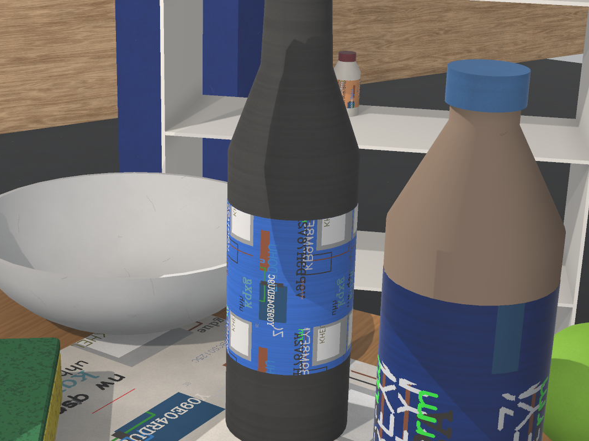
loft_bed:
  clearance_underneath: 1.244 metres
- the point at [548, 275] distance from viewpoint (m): 0.406
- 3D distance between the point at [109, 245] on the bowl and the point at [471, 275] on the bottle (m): 0.38
